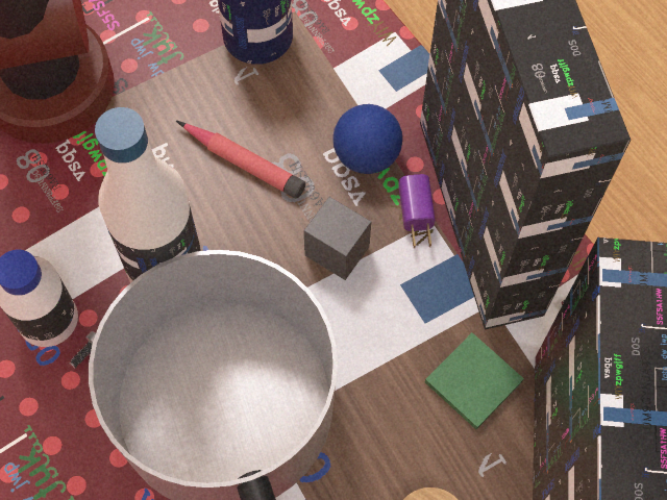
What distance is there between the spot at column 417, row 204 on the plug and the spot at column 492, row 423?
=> About 18.2 cm.
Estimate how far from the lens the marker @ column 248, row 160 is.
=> About 93.6 cm.
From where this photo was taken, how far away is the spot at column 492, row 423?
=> About 86.4 cm.
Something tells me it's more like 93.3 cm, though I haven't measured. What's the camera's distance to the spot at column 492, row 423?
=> About 86.4 cm.
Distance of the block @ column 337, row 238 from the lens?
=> About 87.2 cm.
